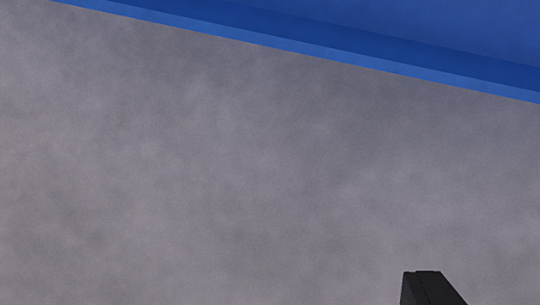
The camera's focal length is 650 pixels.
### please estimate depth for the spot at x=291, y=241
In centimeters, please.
28.9 cm

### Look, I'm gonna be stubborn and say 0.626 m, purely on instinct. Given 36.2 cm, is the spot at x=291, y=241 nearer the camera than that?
yes

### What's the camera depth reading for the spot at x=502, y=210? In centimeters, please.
28.2 cm

